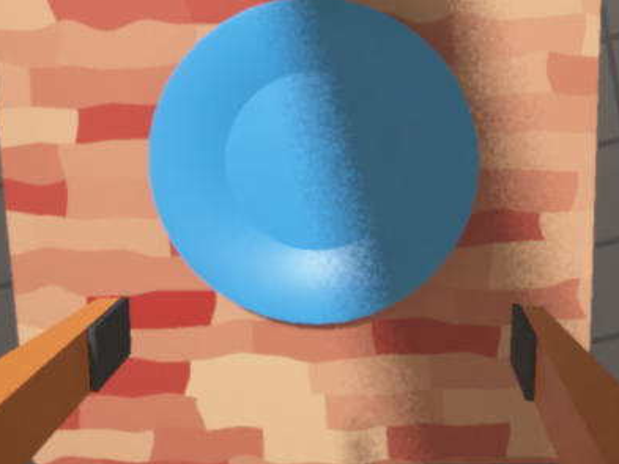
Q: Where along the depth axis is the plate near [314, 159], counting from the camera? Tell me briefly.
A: 364 mm from the camera.
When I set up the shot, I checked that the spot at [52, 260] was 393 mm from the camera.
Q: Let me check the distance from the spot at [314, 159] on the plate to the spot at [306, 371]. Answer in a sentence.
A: I get 117 mm.
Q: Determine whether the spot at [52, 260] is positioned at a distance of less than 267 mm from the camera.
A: No.
